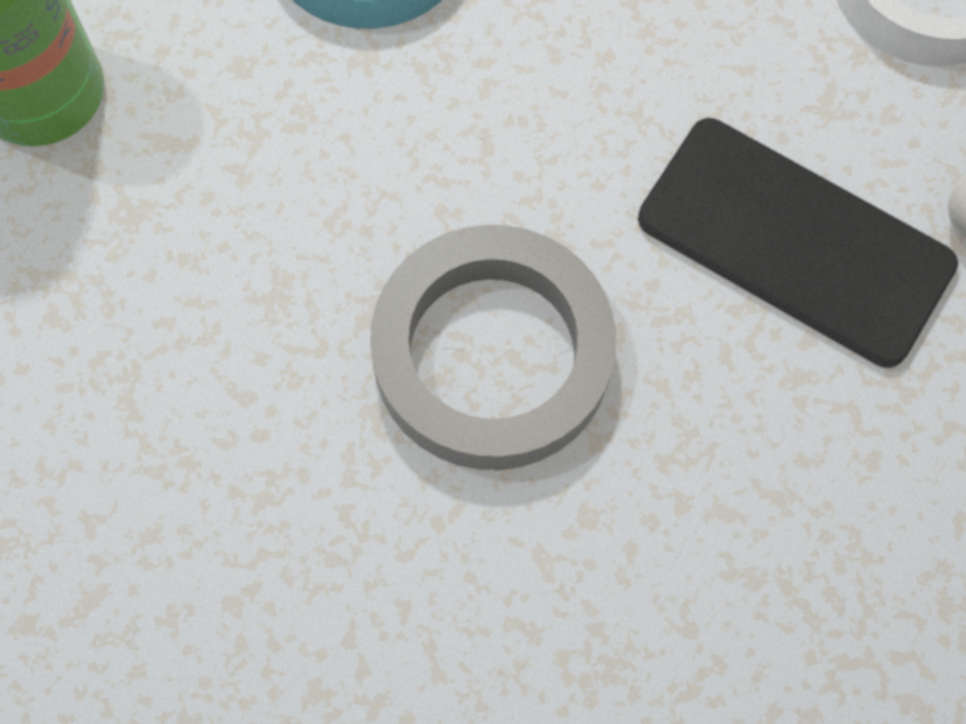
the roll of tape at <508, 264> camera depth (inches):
24.7
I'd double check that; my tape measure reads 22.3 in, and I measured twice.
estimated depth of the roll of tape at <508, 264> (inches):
22.3
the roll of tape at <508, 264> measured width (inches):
3.9
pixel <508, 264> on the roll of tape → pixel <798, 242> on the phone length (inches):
4.9
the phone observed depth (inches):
22.9
